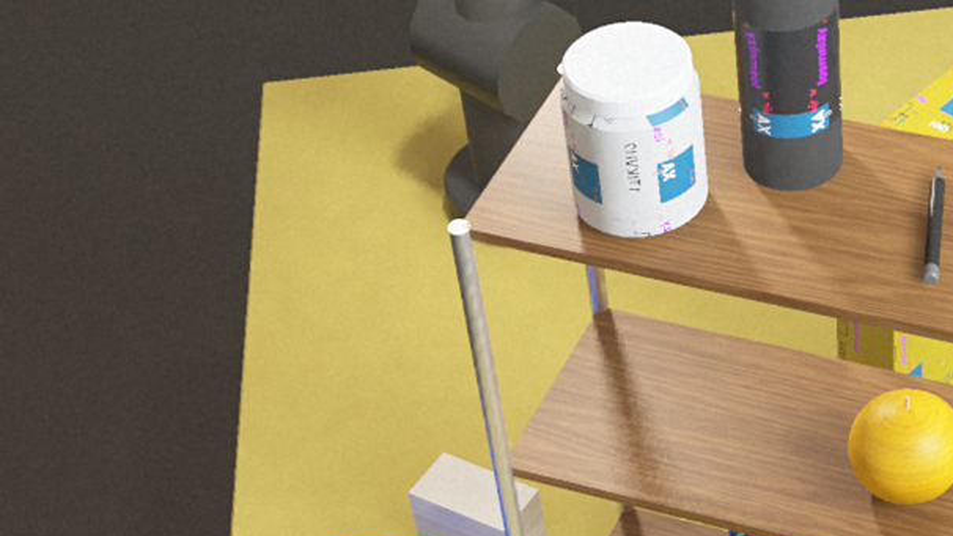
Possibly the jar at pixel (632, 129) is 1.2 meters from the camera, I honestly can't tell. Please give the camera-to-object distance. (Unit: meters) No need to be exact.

1.3

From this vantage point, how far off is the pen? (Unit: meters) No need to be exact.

1.4

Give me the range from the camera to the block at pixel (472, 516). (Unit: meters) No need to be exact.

1.8

